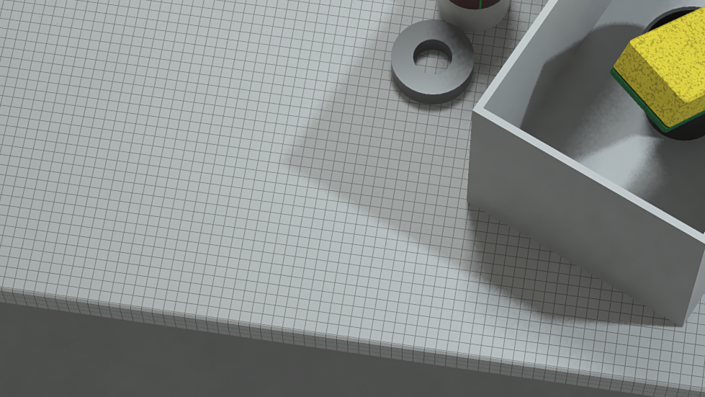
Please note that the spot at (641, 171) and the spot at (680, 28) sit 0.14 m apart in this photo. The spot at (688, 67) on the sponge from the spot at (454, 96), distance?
I get 0.21 m.

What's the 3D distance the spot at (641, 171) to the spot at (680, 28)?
Using the given value, 0.14 m.

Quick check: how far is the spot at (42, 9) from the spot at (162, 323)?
0.26 m

